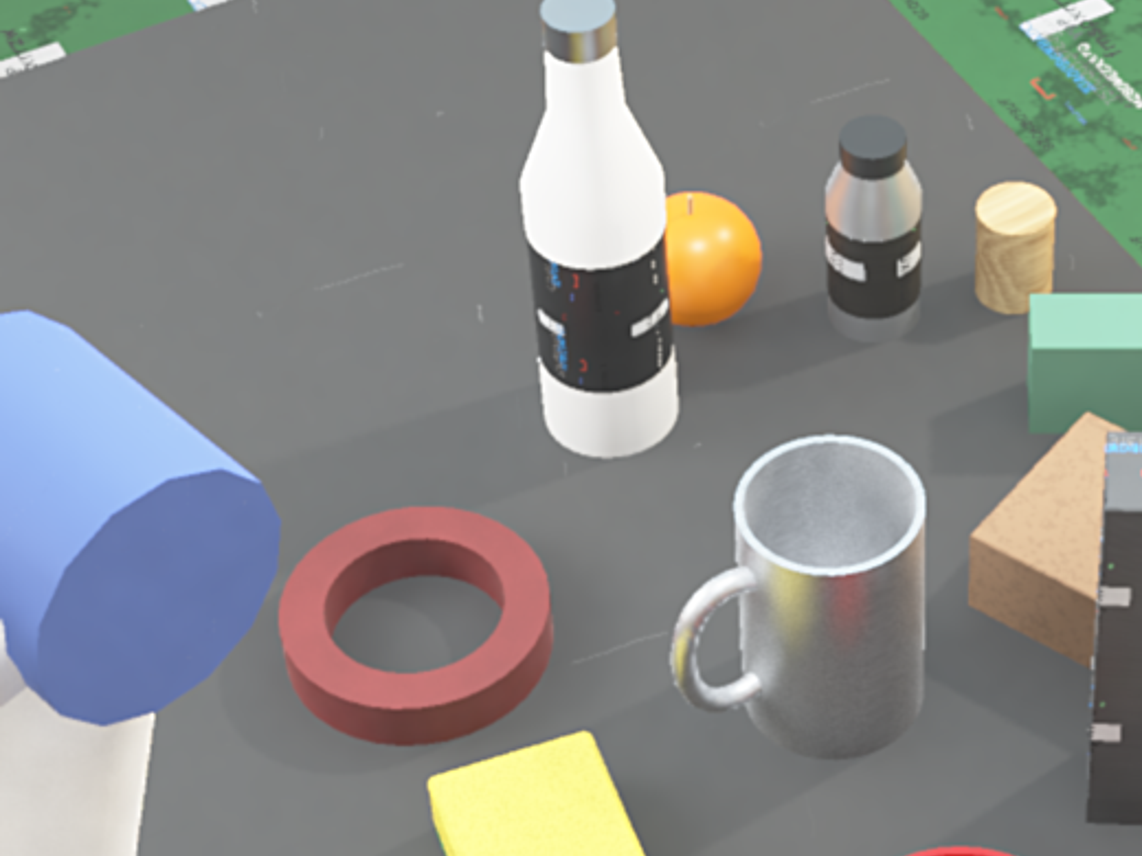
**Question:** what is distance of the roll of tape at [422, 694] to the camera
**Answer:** 1.4 meters

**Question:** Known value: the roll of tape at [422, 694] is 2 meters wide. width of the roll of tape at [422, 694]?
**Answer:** I think there's been a mix-up: it looks like 0.11 meters, not 2 meters.

